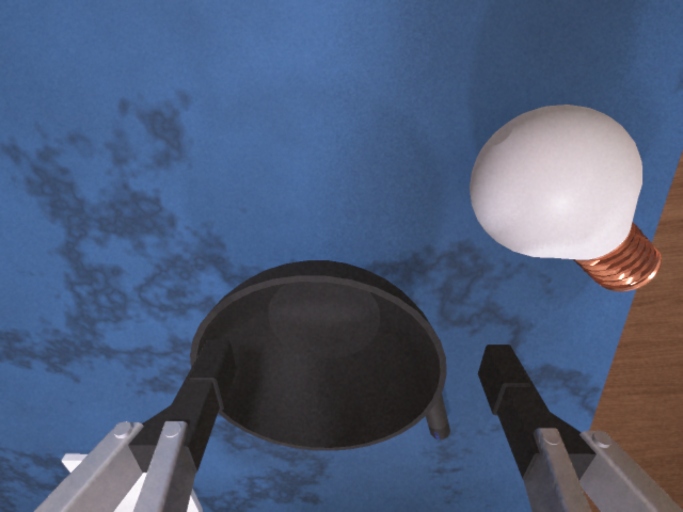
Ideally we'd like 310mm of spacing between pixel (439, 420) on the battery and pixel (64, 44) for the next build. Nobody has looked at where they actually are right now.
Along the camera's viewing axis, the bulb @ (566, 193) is 116mm out.
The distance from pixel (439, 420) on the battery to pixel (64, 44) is 277mm.
